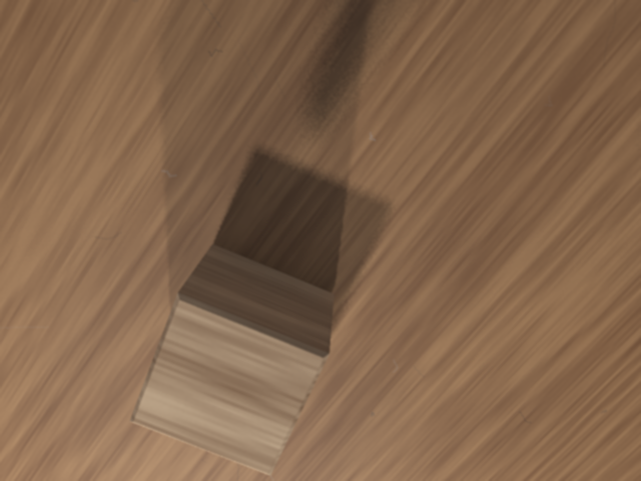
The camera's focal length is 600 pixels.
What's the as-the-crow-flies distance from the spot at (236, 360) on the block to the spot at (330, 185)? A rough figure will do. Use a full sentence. A string stretched from the spot at (236, 360) on the block to the spot at (330, 185) would measure 7 centimeters.
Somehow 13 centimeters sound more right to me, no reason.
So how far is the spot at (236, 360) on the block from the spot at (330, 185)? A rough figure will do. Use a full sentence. The spot at (236, 360) on the block and the spot at (330, 185) are 7 centimeters apart.
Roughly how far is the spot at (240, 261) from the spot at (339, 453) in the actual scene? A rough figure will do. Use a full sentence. A straight line from the spot at (240, 261) to the spot at (339, 453) would be 9 centimeters long.
